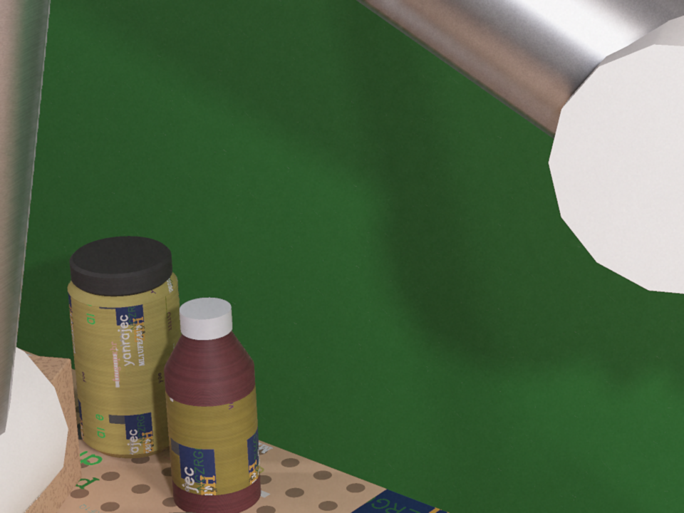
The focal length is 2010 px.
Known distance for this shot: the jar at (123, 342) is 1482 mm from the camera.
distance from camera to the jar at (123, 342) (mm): 1482
